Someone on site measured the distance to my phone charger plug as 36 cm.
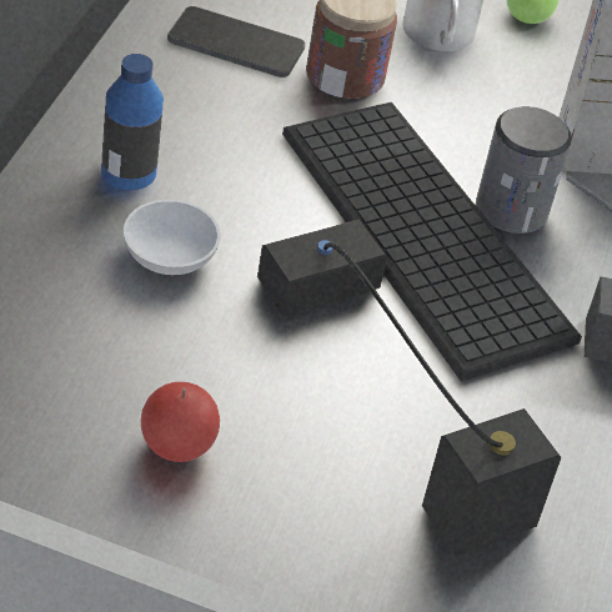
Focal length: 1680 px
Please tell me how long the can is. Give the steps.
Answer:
Depth ≈ 164.5 cm
Edge pixels: (503, 231), (540, 109)
Span in pixels = √((540 - 503)² + (231 - 109)²) = 127 px
Actual span = depth × span in pixels / focal length = 164.5 × 127 / 1680 = 12.4 cm
